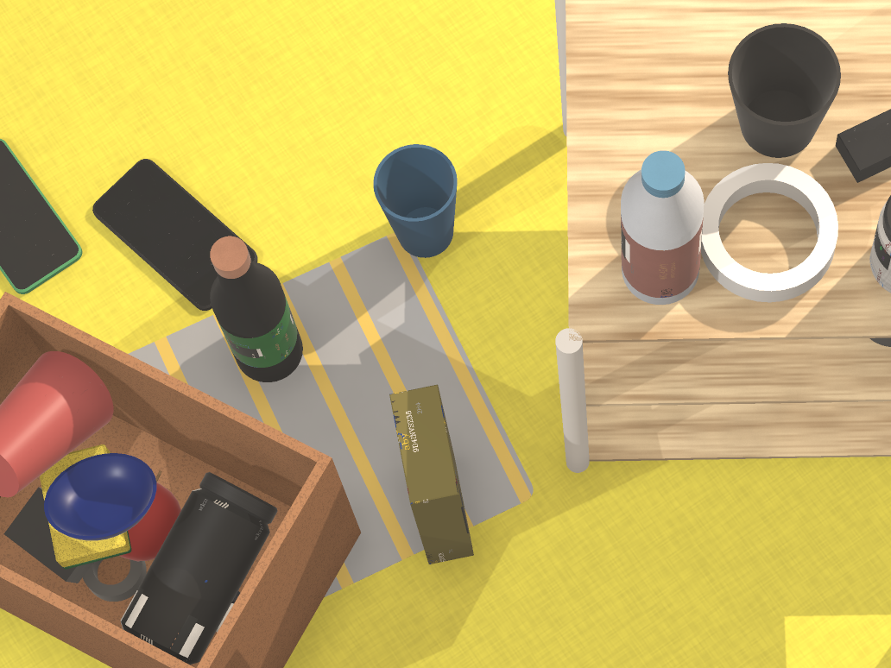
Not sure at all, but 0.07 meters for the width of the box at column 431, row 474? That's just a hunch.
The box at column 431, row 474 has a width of 0.04 meters.
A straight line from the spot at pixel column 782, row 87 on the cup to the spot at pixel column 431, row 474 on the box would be 0.41 meters long.
